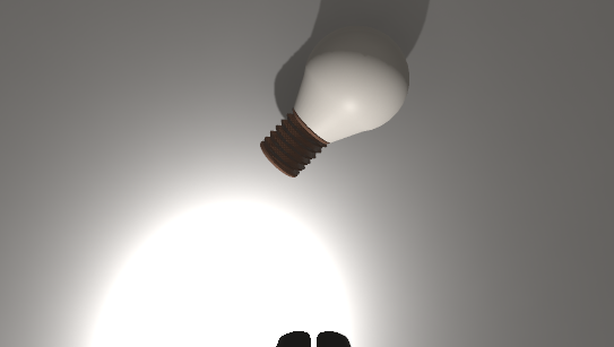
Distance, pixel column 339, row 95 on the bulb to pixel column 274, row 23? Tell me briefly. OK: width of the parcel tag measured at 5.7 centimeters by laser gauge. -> About 6.5 centimeters apart.
